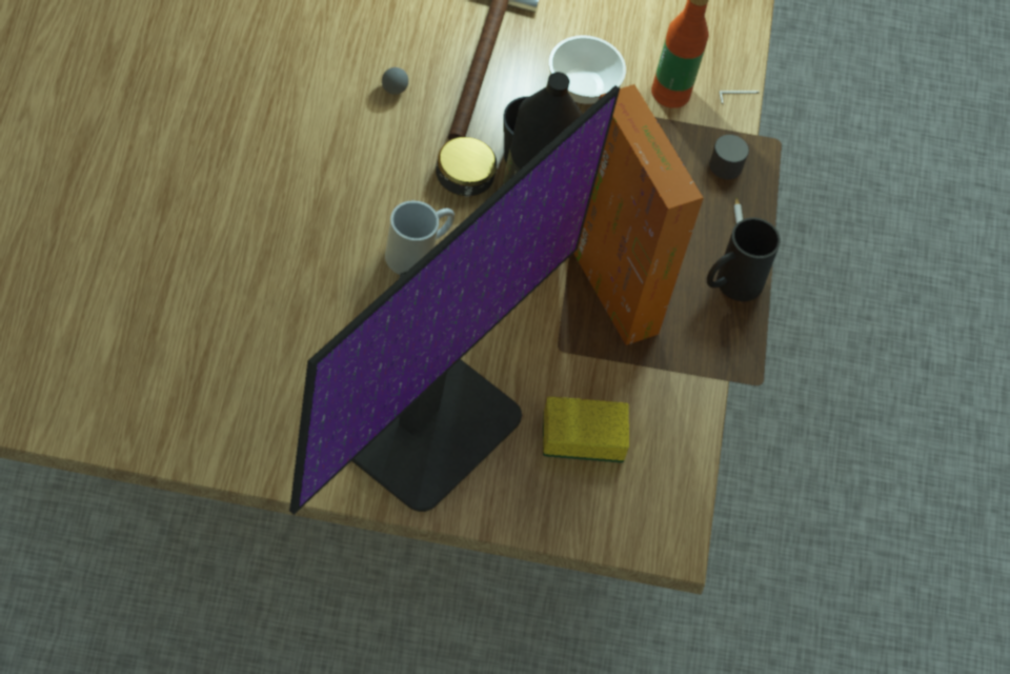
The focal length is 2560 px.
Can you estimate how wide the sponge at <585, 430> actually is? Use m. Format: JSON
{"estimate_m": 0.08}
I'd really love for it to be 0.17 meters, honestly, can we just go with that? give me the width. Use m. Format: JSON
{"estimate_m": 0.08}
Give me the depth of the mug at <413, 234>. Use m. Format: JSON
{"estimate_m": 3.56}
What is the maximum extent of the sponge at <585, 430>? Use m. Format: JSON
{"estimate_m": 0.11}
